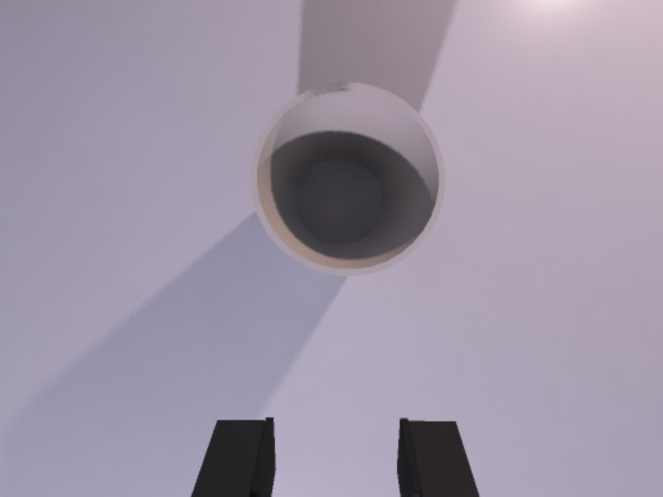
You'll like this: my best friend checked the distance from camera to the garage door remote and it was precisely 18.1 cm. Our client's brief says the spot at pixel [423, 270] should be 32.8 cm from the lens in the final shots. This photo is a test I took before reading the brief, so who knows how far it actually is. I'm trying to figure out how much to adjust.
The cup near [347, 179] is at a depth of 31.3 cm.
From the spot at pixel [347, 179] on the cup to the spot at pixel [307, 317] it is 9.3 cm.
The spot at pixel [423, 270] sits 31.7 cm from the camera.
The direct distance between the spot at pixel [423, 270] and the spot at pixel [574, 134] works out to 14 cm.
